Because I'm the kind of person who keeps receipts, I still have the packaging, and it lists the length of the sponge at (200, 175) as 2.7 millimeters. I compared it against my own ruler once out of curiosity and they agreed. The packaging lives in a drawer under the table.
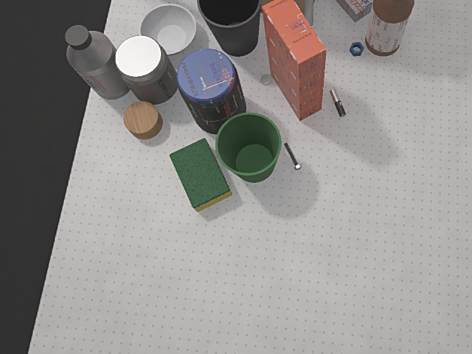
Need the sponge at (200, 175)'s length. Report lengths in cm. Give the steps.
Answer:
2.7 millimeters can't be right, so I'll go by the picture.
Depth ≈ 75.0 cm
Opposite edges: (186, 146), (214, 203)
Apparent size = √((214 − 186)² + (203 − 146)²) = 64 px
Focal length ≈ 540 px
Actual size = depth × apparent size ÷ focal length = 75.0 × 64 ÷ 540 = 8.9 cm
